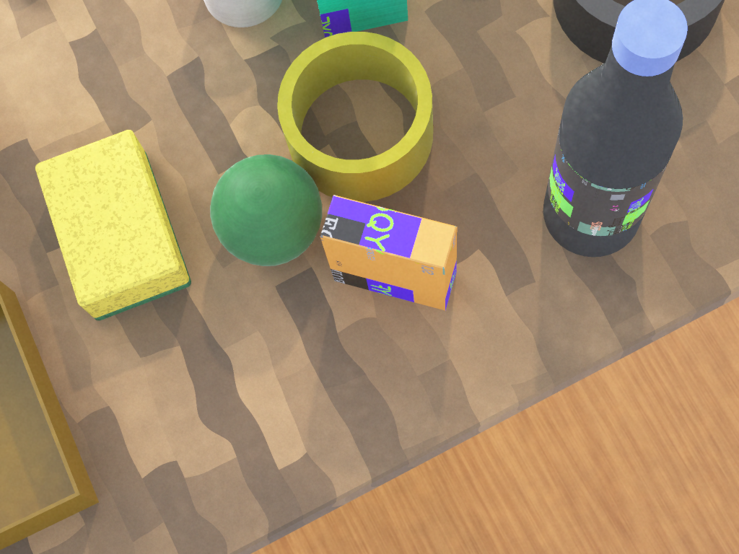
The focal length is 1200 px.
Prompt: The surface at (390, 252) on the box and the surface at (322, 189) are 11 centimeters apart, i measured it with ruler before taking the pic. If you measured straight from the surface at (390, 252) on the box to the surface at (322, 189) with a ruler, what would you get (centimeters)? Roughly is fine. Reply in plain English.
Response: It comes to 11 centimeters.

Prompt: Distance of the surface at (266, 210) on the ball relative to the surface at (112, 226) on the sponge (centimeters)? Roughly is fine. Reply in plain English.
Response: 10 centimeters

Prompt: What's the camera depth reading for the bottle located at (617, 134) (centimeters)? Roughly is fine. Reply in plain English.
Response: Depth: 56 centimeters.

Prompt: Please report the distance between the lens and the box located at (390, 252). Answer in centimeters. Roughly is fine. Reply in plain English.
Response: The depth is 63 centimeters.

